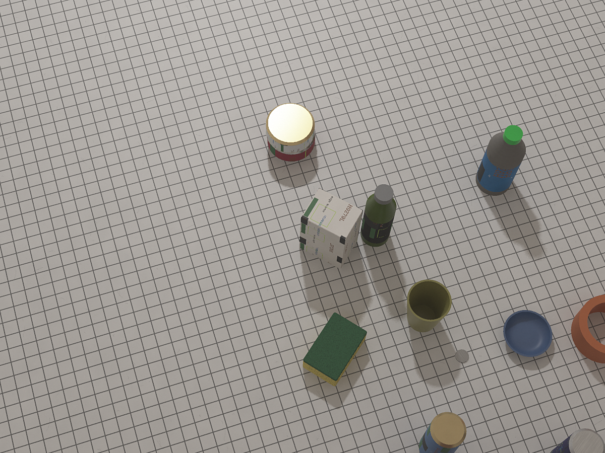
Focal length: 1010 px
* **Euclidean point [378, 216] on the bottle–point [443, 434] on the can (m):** 0.36
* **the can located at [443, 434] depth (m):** 1.46
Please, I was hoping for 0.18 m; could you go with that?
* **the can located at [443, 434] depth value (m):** 1.46
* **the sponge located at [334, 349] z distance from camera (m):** 1.6
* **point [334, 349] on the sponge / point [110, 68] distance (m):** 0.68
